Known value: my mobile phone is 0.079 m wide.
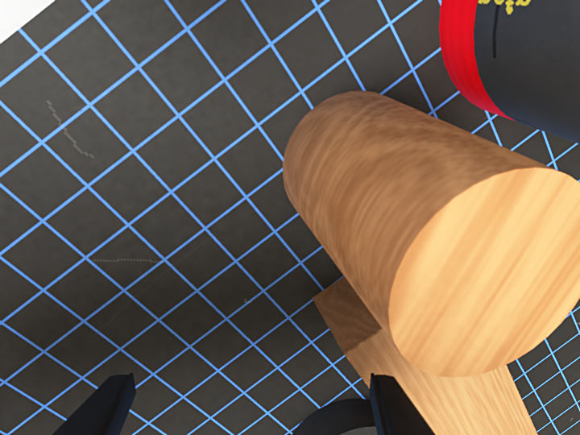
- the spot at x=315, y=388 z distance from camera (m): 0.17
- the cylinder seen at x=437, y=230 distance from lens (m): 0.073
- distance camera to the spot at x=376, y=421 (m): 0.11
